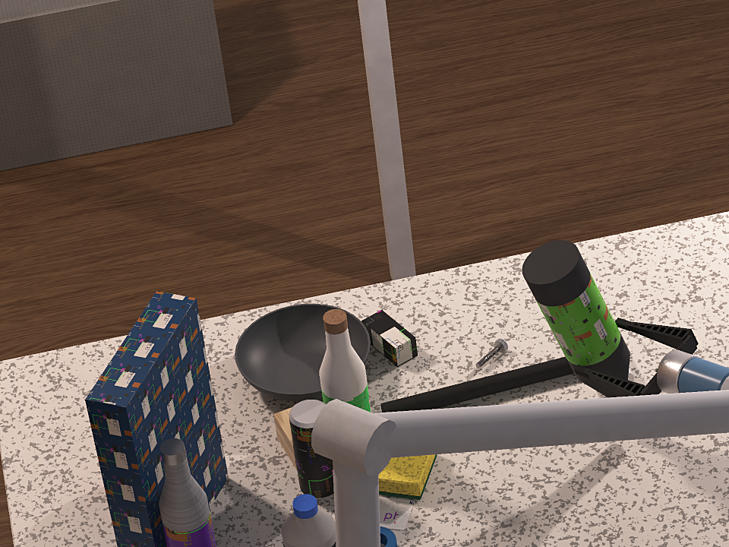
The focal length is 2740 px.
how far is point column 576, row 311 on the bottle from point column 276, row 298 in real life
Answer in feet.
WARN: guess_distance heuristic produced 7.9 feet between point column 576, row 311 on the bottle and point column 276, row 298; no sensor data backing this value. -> About 6.4 feet.
